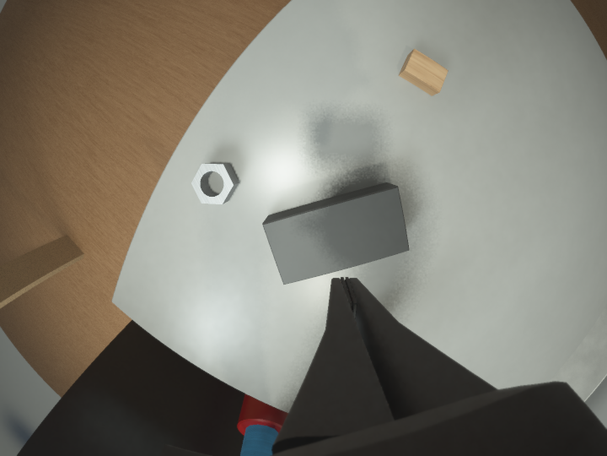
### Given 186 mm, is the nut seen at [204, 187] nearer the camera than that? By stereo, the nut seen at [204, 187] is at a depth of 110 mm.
Yes

